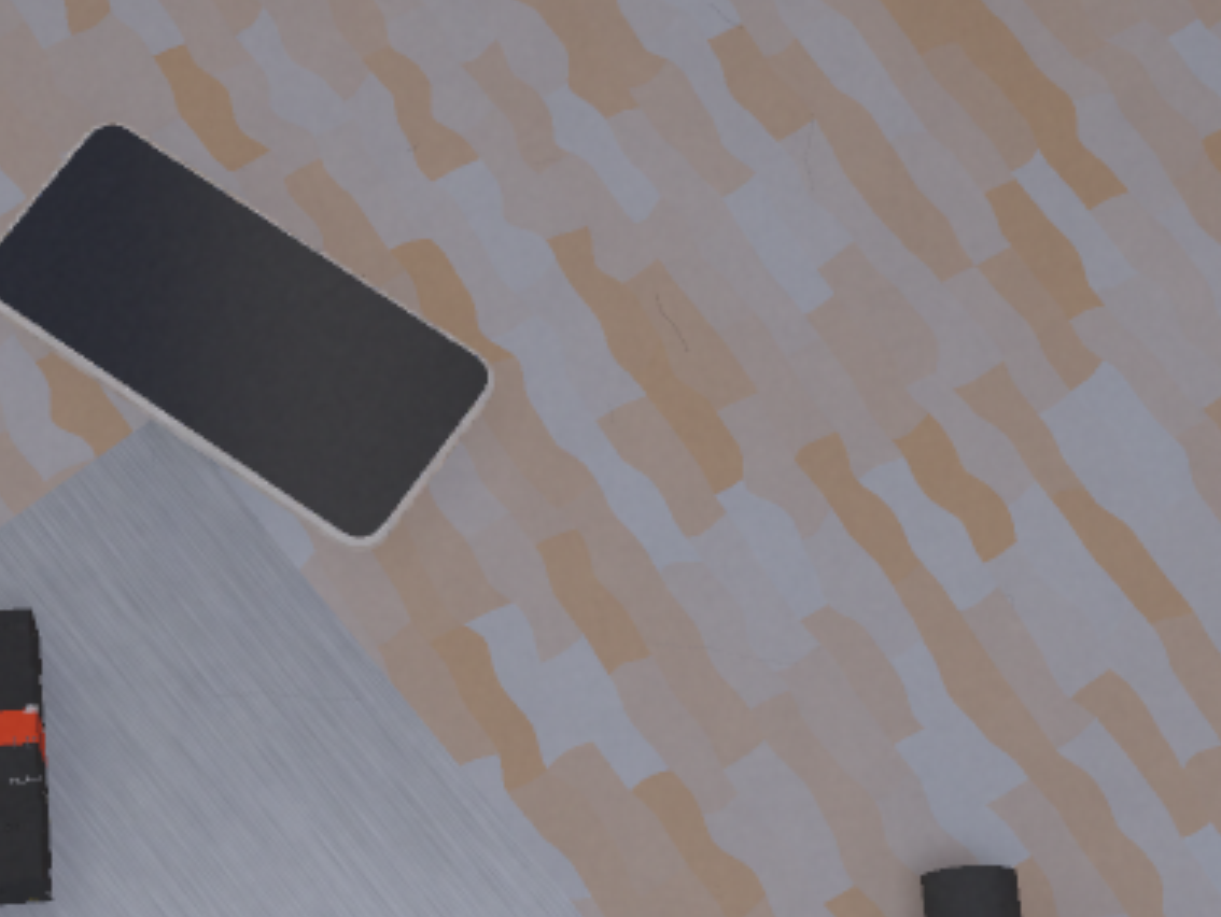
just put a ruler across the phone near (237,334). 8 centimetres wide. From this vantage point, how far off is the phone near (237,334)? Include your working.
Actual span ≈ 8.0 cm (your figure)
Edges: (169, 428), (296, 237)
Span in the image = √((296 − 169)² + (428 − 237)²) = 229 px
Focal length ≈ 2720 px
Distance = focal length × actual span ÷ span in the image = 2720 × 8.0 ÷ 229 = 95.0 cm
